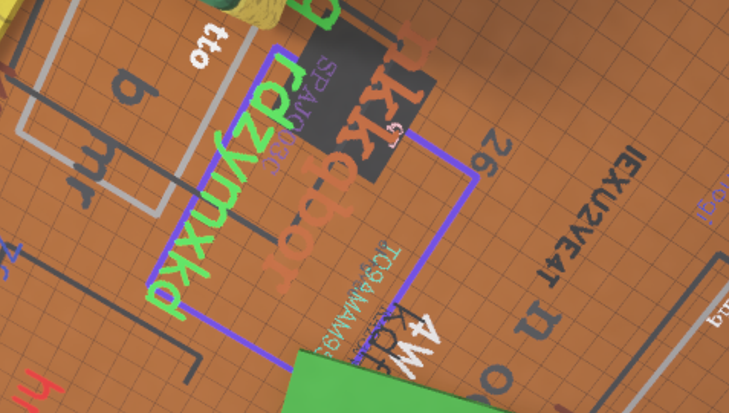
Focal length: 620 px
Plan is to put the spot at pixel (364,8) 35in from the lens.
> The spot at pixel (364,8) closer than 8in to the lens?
yep
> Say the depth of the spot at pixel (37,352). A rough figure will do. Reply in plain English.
The scene depth at the spot at pixel (37,352) is 8in.
